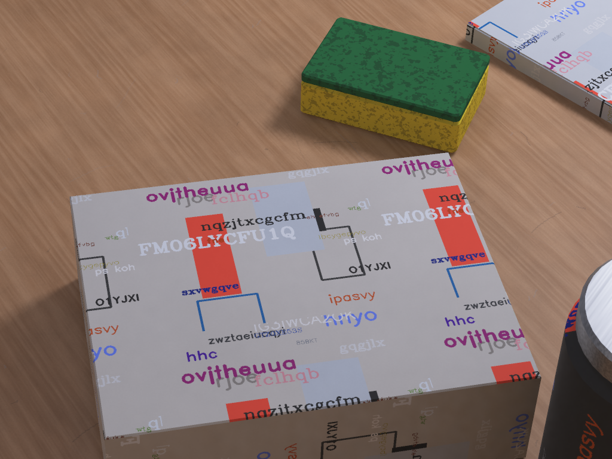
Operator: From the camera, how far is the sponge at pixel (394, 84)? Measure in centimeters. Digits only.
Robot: 94.3
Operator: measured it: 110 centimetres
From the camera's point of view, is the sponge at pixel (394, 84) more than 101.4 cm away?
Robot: Yes
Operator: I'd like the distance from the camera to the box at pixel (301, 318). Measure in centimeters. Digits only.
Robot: 88.5
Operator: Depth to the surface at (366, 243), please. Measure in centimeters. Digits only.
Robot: 93.1
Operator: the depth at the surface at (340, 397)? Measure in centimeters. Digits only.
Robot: 84.4
